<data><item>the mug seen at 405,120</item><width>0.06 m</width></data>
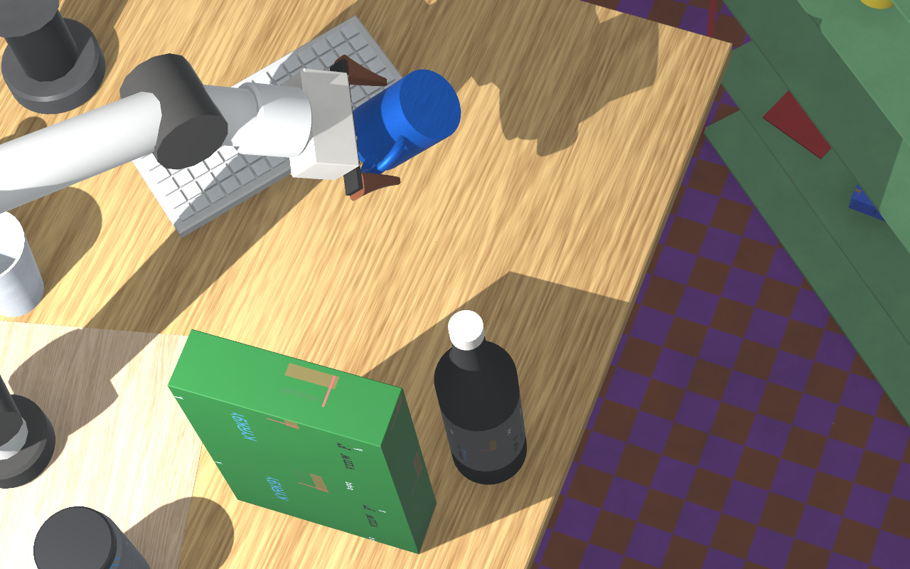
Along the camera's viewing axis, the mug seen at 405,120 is 1.42 m out.
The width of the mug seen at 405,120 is 0.06 m.
